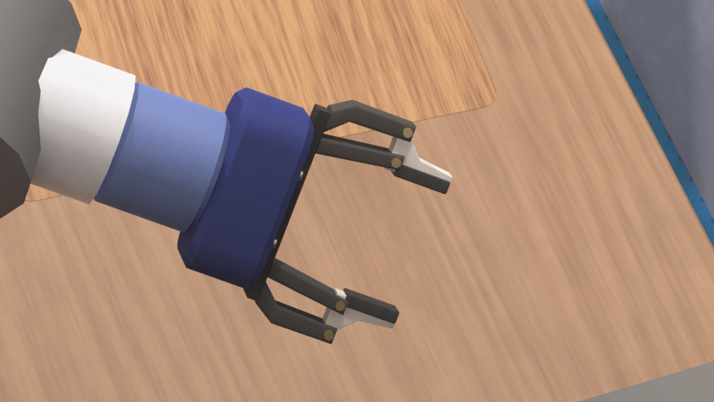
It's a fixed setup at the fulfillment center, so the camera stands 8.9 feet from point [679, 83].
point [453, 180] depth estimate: 6.3 feet
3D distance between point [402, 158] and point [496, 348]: 0.6 feet
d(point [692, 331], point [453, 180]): 0.5 feet
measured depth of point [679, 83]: 8.9 feet
